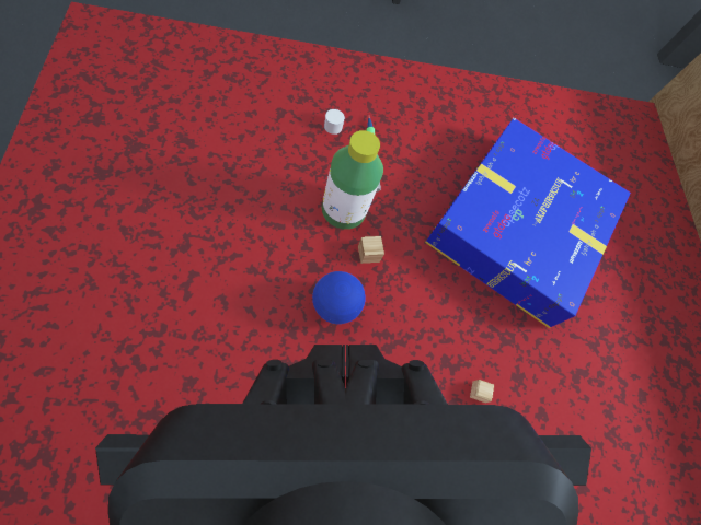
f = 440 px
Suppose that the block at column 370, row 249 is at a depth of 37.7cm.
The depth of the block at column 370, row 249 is 37.7cm.
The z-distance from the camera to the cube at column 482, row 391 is 34.8cm.
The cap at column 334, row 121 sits 42.9cm from the camera.
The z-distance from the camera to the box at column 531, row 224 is 39.2cm.
